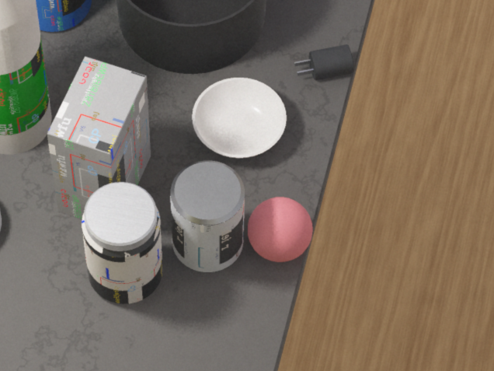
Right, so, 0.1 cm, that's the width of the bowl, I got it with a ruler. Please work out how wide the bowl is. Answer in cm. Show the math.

0.1 cm can't be right, so I'll go by the picture.
Distance from the camera ~ 201.8 cm
Edges: (193, 117), (286, 117)
Size in the image = 286 - 193 = 93 px
Focal length ~ 1890 px
True size = distance from the camera * size in the image / focal length = 201.8 * 93 / 1890 = 9.9 cm
